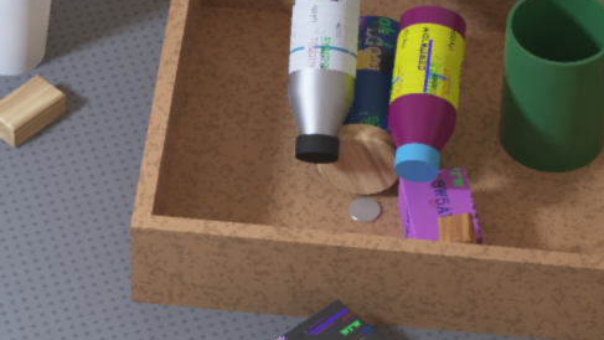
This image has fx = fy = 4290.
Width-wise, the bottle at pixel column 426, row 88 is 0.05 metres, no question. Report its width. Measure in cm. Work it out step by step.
Actual size = 5.0 cm (from the question)
No estimate is needed, so the answer is 5.0 cm.
